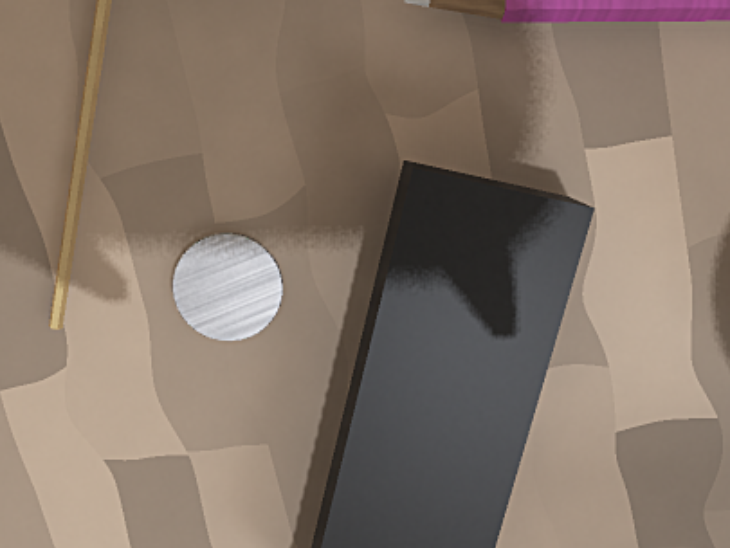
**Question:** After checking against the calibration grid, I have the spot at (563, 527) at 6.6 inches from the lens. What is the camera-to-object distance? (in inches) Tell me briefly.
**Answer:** Relative to the camera, the spot at (563, 527) sits at a depth of 6.6 inches.

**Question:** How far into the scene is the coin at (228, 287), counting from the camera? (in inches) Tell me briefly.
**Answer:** The z-distance from the camera to the coin at (228, 287) is 6 inches.

